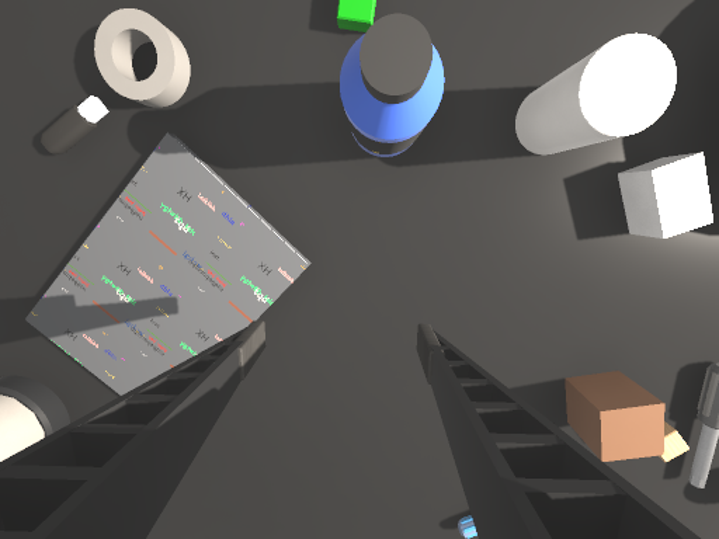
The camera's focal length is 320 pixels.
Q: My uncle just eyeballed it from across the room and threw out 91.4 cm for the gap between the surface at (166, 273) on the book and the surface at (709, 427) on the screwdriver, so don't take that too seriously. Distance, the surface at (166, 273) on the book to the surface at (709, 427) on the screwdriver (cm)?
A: 47.2 cm
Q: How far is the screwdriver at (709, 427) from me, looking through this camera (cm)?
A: 26.9 cm
